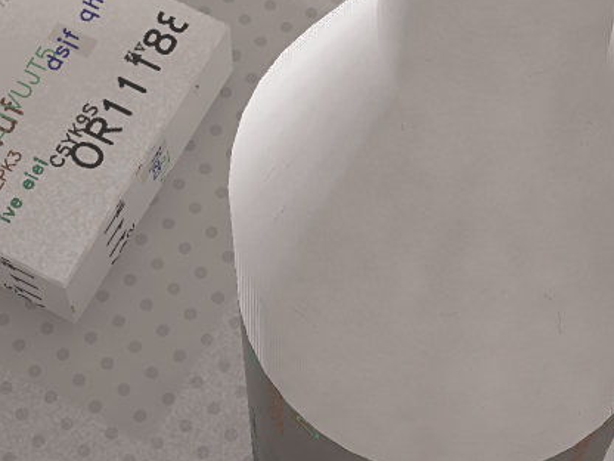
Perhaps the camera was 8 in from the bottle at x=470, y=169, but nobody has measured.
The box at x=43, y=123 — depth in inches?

19

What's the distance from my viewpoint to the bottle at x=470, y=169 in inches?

10

